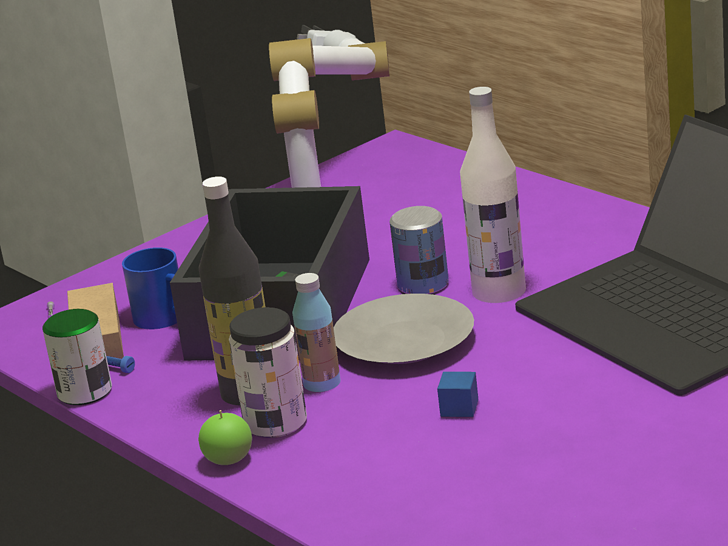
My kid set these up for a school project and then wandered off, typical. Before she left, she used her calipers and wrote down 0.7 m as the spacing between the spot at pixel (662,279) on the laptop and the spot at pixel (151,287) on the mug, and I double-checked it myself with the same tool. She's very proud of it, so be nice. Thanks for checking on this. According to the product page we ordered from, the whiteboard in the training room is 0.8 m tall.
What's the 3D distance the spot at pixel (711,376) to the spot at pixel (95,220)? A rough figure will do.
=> roughly 2.5 m
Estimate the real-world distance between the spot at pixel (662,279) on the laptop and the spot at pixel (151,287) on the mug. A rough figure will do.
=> 0.7 m
